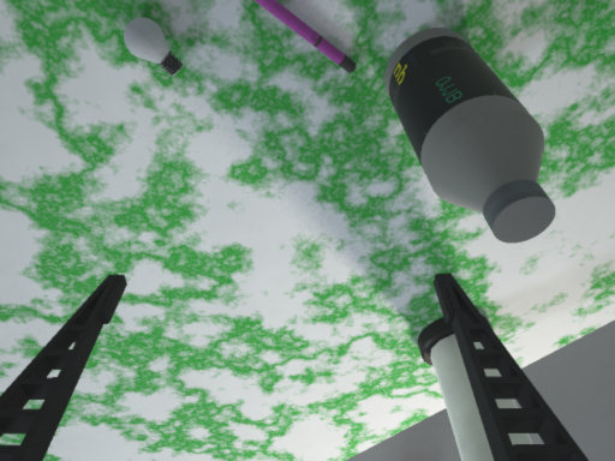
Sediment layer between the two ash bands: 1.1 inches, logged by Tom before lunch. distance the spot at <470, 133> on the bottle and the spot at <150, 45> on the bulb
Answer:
Approximately 7.6 inches.
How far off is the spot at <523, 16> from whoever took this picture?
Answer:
Approximately 12.8 inches.
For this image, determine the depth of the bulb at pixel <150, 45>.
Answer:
Approximately 11.4 inches.
